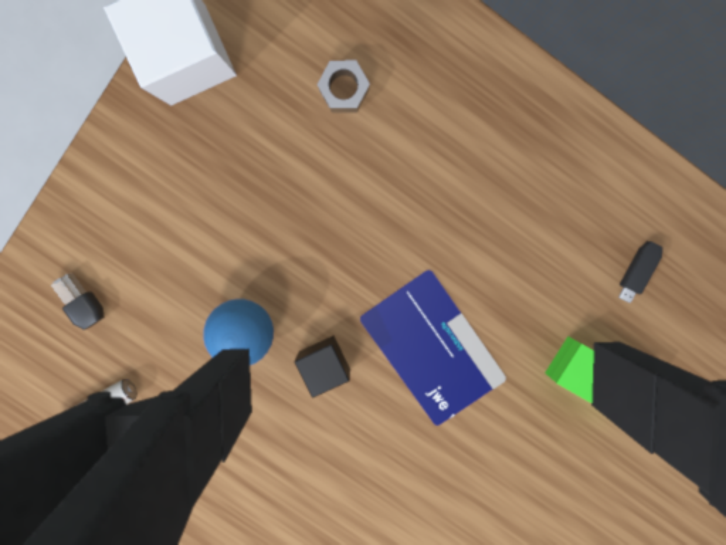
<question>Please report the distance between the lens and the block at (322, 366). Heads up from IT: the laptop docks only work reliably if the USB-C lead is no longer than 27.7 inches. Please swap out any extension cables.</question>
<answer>11.3 inches.</answer>
